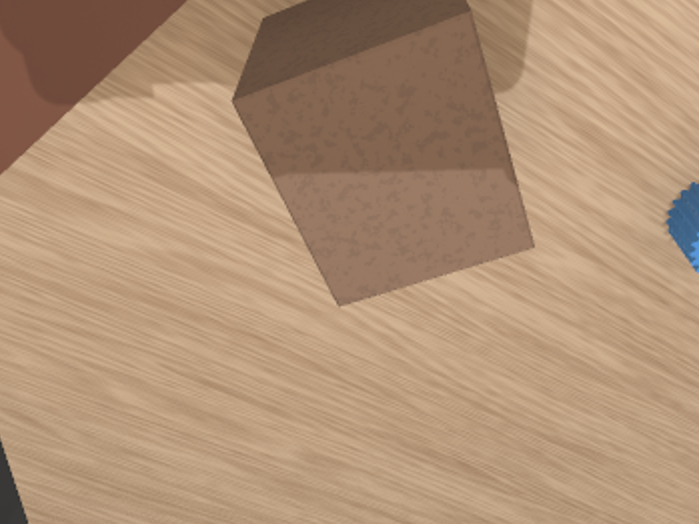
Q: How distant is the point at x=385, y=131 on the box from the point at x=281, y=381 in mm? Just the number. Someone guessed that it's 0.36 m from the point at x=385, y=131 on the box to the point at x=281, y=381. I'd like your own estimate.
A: 172
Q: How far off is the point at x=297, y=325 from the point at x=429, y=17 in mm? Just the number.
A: 161
